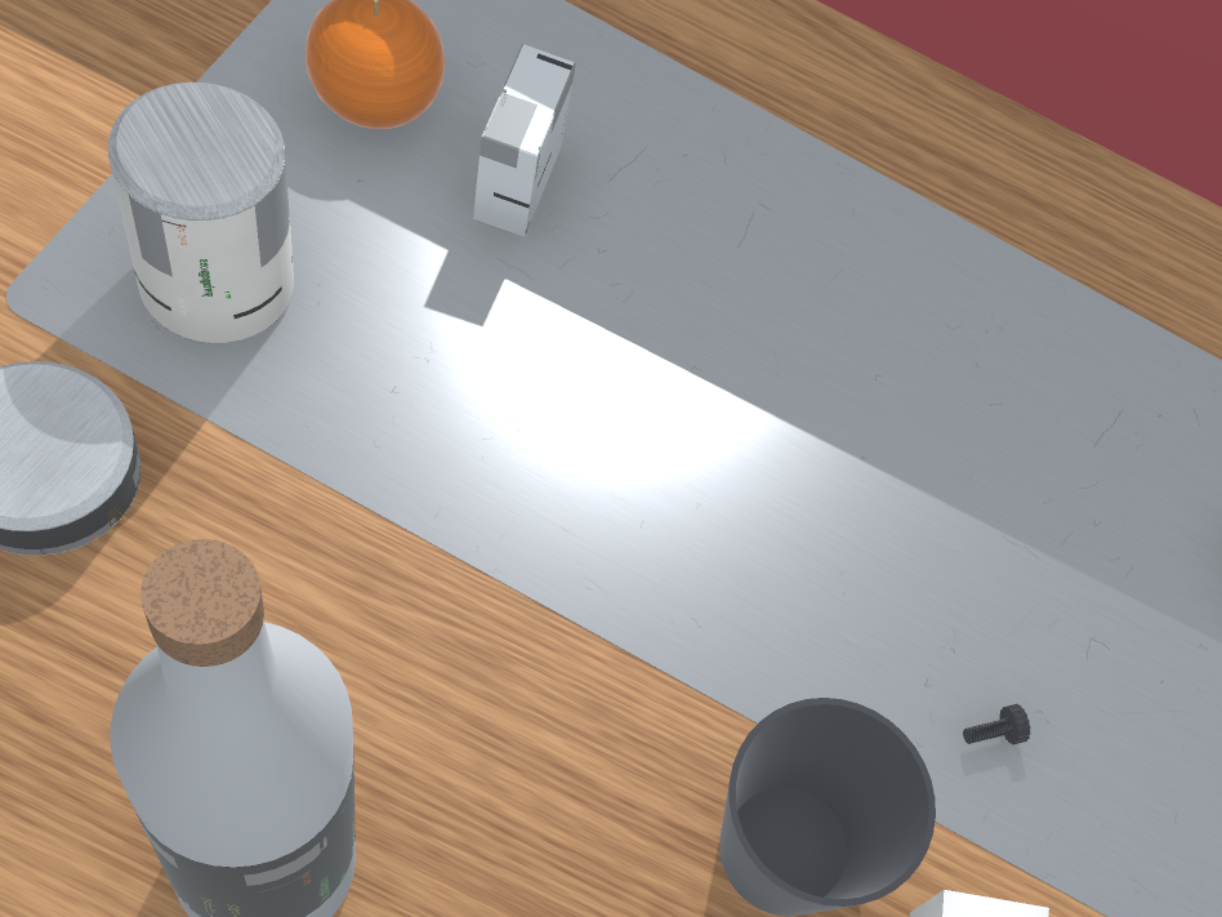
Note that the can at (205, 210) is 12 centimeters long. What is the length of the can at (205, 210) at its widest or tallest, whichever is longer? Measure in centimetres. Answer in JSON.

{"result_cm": 12}

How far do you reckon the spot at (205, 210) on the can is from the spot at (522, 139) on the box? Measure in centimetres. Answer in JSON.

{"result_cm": 16}

